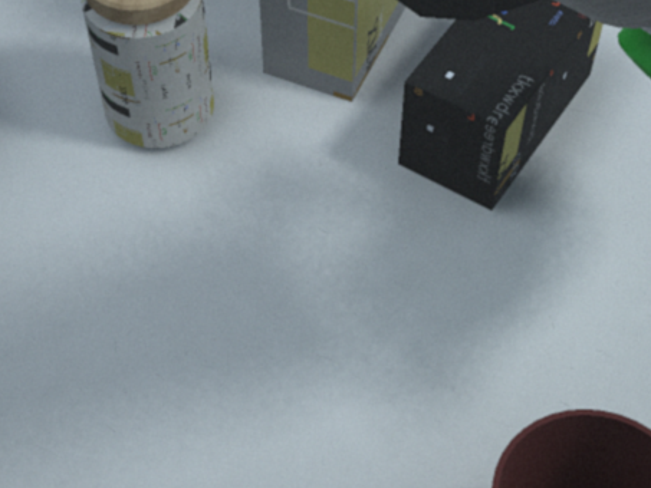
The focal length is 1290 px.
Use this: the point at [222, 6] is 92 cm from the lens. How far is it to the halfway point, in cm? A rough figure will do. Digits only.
46

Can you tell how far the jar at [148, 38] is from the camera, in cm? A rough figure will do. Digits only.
76

